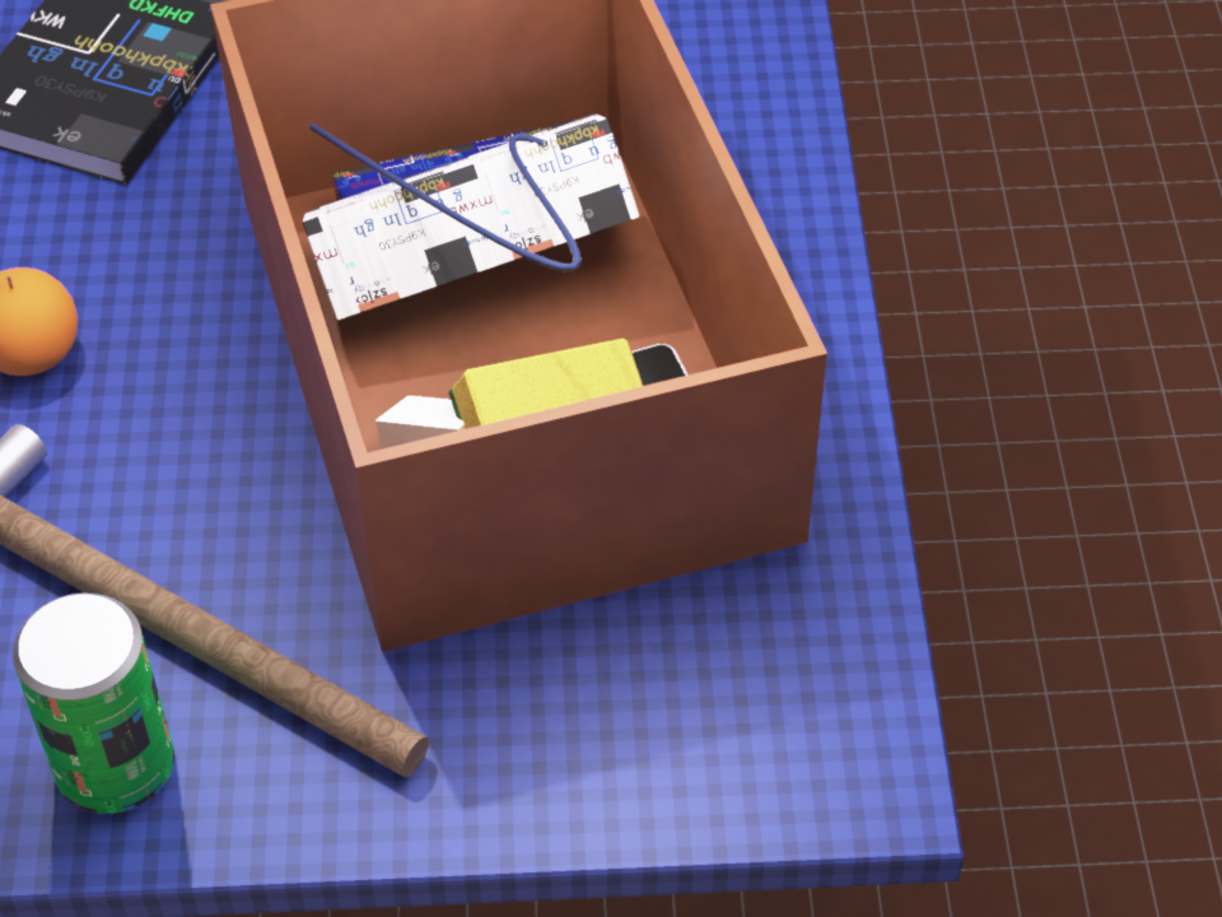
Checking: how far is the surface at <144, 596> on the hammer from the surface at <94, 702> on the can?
0.15 meters
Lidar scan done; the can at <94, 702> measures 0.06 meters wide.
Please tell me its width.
0.06 meters
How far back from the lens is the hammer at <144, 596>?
1.26 meters
